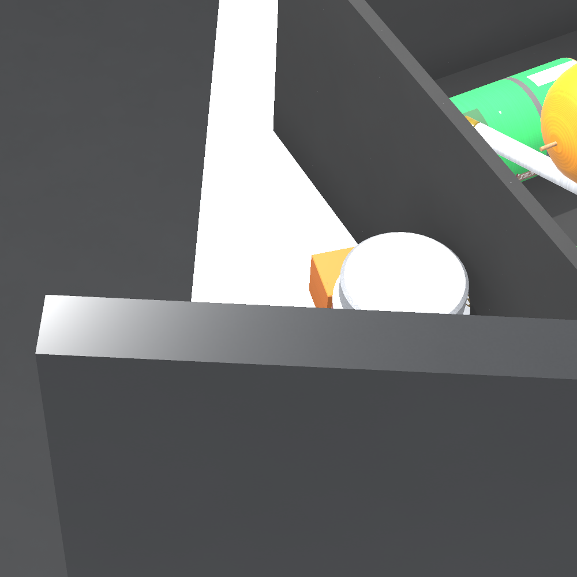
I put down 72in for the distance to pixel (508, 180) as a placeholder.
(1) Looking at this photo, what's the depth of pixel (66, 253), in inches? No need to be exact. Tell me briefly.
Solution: 81in, roughly.
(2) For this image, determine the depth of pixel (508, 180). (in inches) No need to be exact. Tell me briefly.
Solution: 31in.
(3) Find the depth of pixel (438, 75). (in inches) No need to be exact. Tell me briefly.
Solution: About 42in.
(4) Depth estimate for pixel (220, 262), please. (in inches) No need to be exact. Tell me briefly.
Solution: 38in or so.
